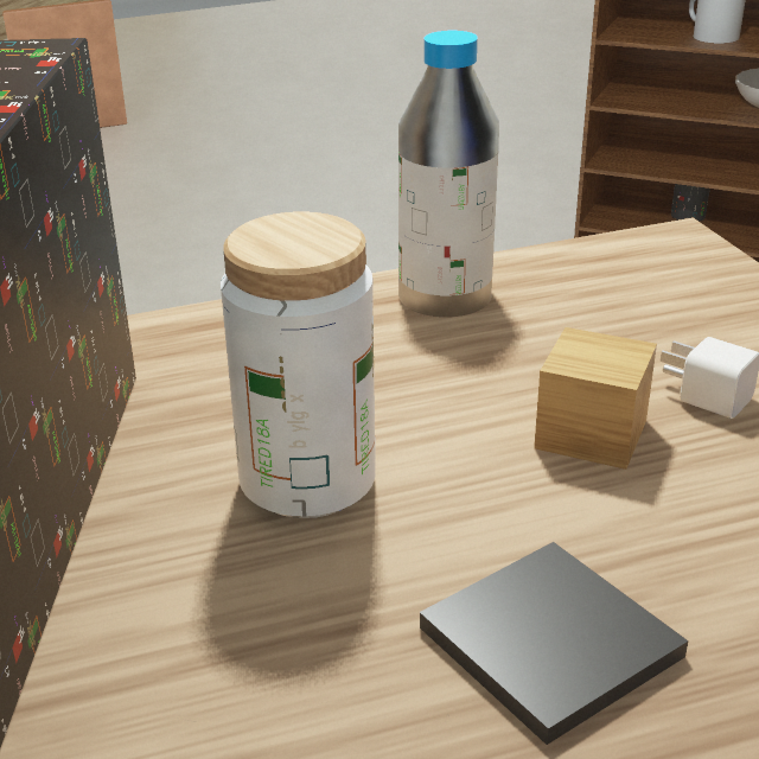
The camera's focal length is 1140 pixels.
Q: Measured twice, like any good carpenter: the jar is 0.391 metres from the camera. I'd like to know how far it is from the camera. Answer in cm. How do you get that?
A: Depth = 39.1 cm (from the question)
There's nothing to calculate: the depth is 39.1 cm.
